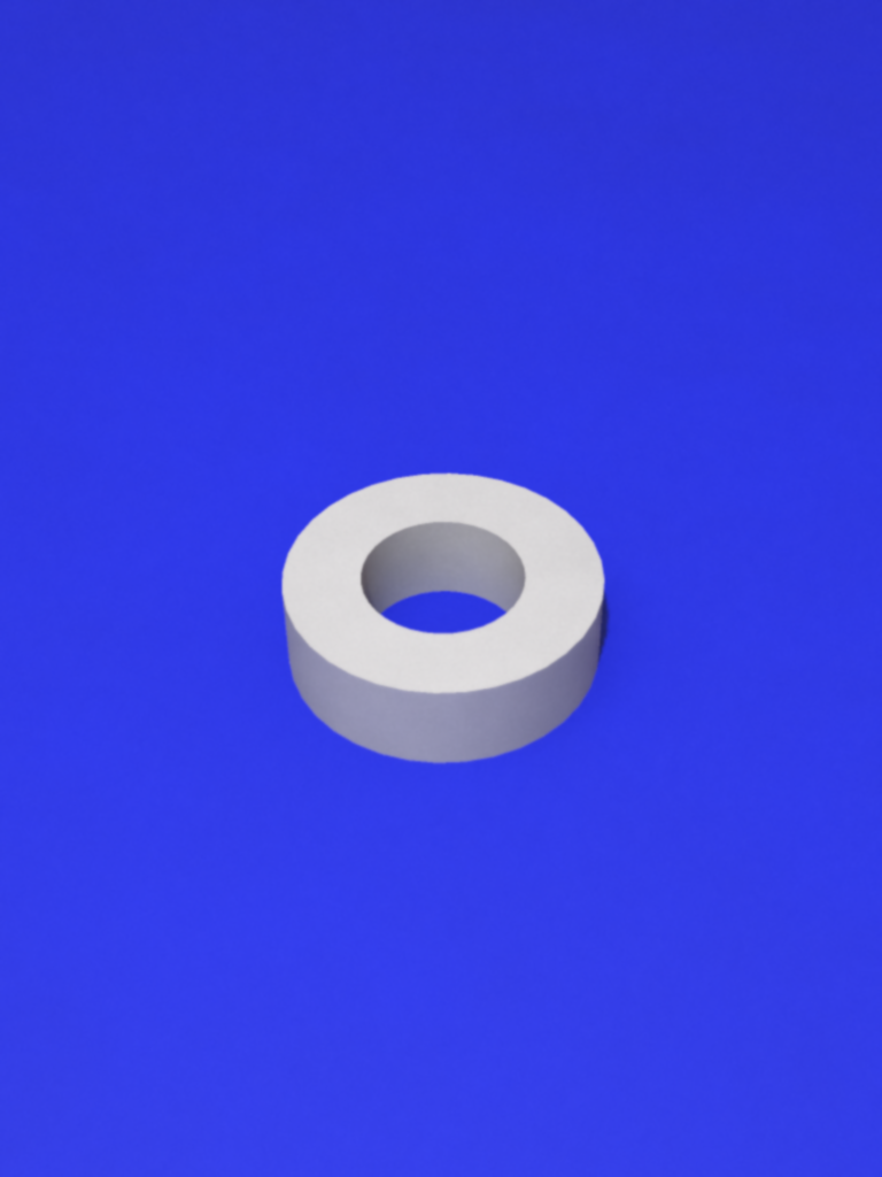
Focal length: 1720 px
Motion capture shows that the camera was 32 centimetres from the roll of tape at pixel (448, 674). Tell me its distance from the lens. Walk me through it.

Distance from the camera = 32.0 cm (from the question)
So the depth is 32.0 cm.
